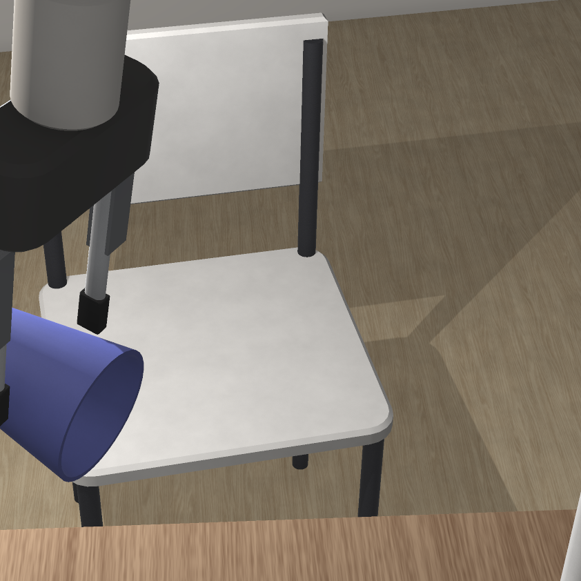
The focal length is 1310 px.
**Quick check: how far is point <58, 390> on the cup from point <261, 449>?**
The distance is about 39.3 in.

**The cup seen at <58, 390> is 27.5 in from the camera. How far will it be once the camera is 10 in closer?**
It works out to 17.5 in.

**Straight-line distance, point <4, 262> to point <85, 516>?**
44.1 in

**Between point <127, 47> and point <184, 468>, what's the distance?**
21.9 in

